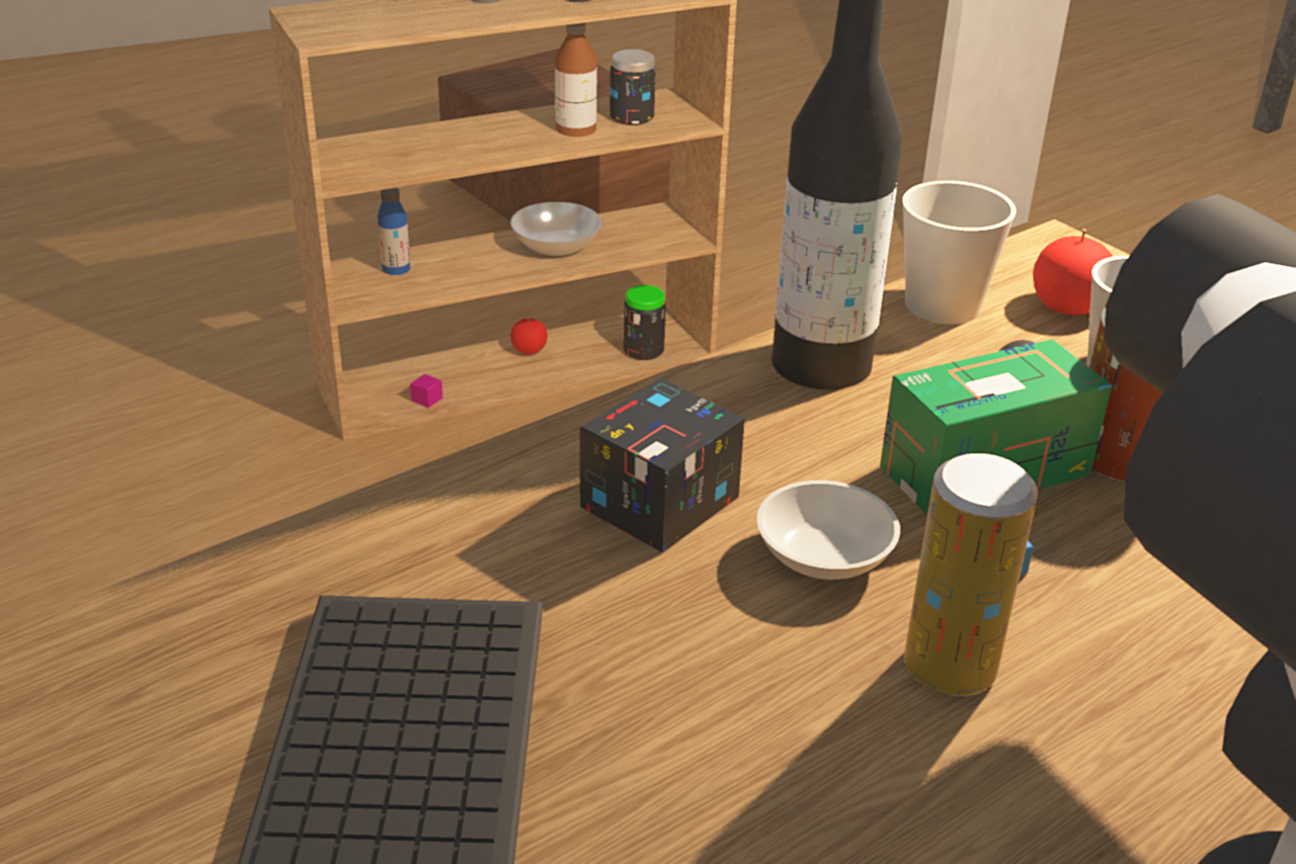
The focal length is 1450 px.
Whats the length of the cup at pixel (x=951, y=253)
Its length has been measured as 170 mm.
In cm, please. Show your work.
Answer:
Physical size = 17.0 cm (given)
Answer: 17.0 cm
